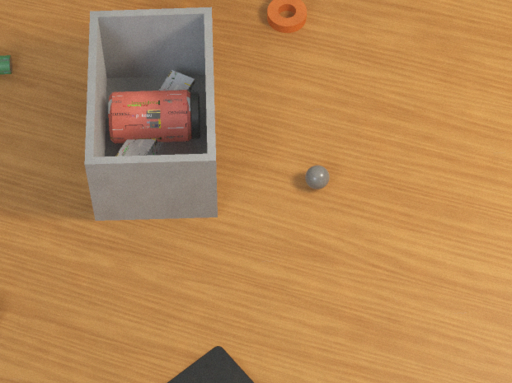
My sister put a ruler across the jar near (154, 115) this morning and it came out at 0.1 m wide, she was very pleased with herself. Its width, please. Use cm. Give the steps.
Real size ≈ 10.0 cm (your figure)
There's nothing to calculate: the width is 10.0 cm.
